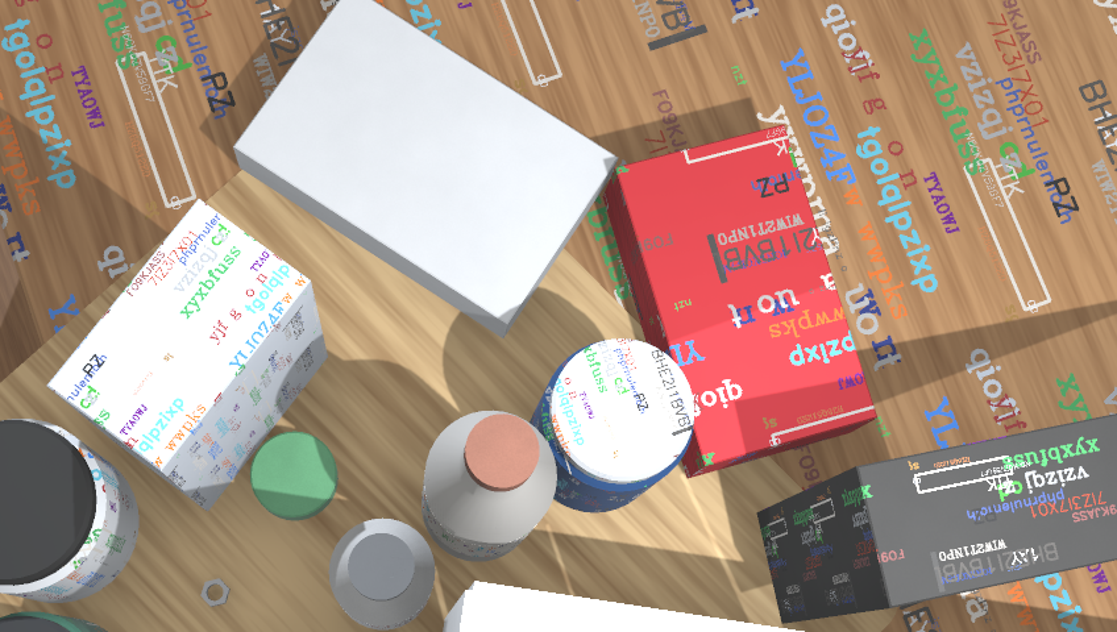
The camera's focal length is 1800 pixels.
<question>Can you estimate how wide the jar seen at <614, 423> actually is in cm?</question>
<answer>7 centimeters</answer>
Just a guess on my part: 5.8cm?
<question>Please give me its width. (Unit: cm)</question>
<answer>7 centimeters</answer>
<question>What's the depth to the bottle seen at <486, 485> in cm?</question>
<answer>72.5 centimeters</answer>
